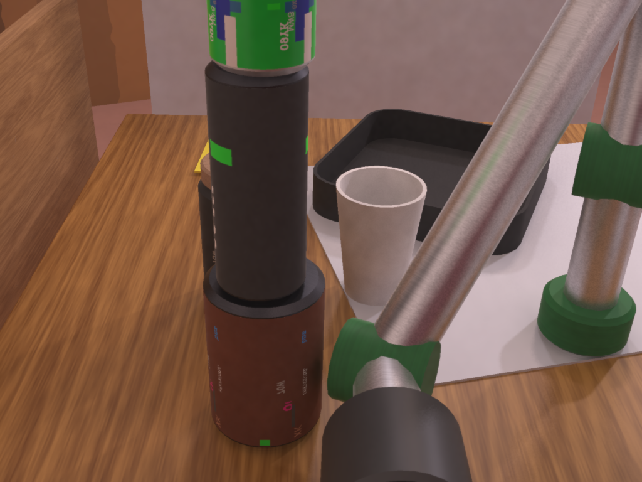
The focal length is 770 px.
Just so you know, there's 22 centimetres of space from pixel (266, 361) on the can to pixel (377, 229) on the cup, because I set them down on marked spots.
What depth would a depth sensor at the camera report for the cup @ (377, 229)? It's 76 centimetres away.
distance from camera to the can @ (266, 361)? Depth: 59.3 centimetres.
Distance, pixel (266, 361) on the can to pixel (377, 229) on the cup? It comes to 22 centimetres.
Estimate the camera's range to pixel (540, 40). The camera is 146.5 centimetres from pixel (540, 40).
